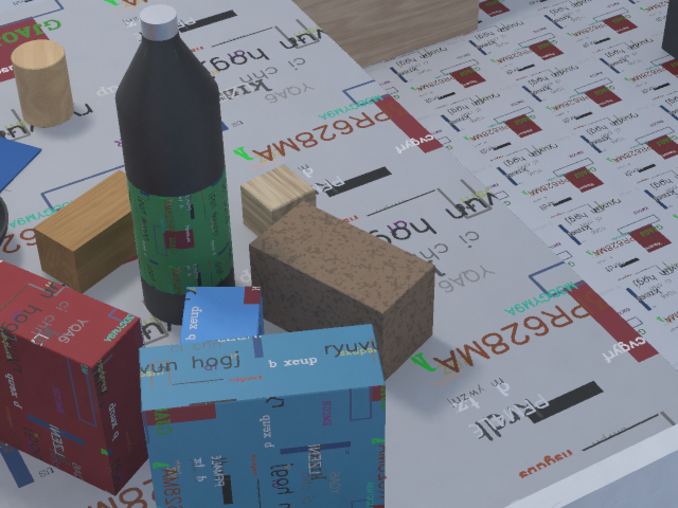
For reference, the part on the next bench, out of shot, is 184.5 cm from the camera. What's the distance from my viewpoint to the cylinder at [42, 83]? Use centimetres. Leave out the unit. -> 154.2
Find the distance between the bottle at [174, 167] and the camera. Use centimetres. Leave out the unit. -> 122.1
